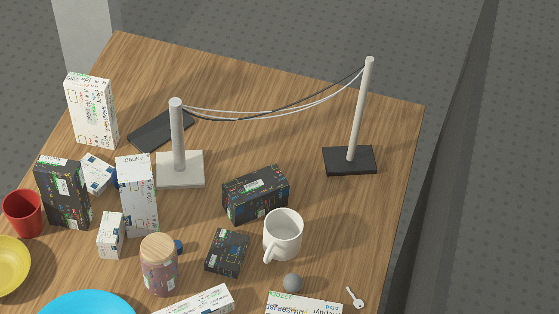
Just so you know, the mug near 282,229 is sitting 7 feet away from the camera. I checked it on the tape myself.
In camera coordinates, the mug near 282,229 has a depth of 7 feet.
